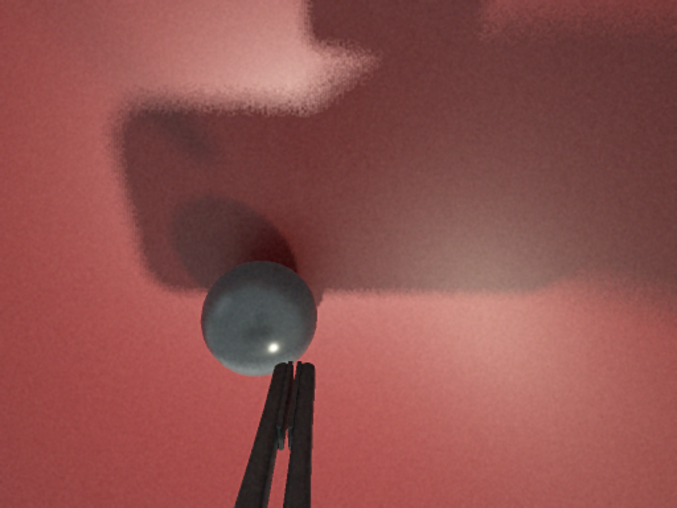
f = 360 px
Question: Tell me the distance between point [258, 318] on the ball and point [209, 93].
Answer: 7.3 centimeters

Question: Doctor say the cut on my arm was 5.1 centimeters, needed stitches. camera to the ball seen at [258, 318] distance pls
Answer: 10.8 centimeters

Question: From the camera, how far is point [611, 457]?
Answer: 18.7 centimeters

